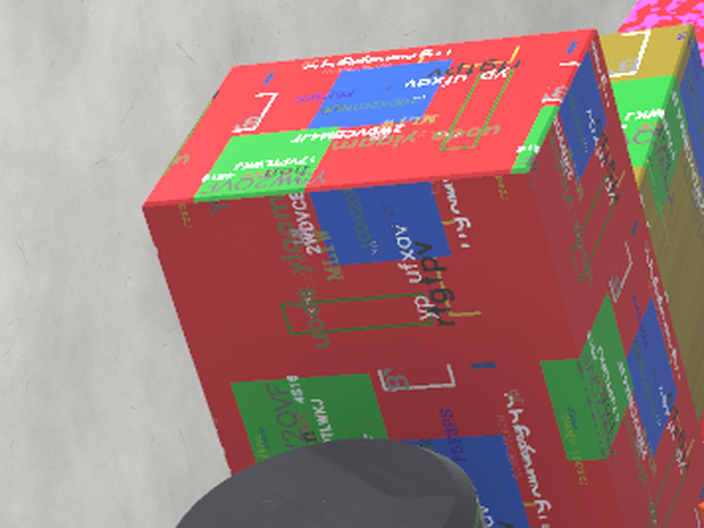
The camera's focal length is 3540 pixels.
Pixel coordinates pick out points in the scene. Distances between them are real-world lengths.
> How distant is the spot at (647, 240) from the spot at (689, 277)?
127 millimetres
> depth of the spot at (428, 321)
813 millimetres
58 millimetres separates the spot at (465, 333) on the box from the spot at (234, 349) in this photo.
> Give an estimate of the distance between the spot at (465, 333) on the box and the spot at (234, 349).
58 millimetres
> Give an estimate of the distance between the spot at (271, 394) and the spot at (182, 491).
555 millimetres
